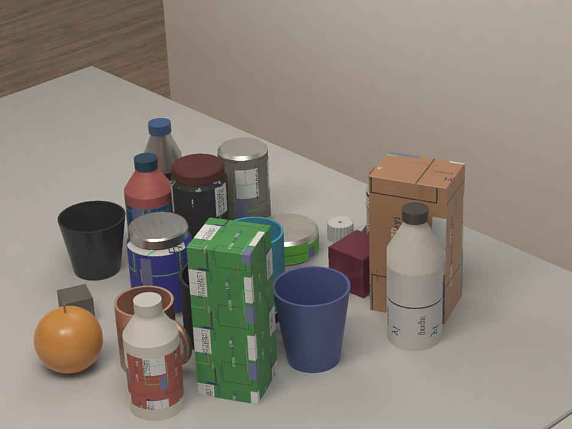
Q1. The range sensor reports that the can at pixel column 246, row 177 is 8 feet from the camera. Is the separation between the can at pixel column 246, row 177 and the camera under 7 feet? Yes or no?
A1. No

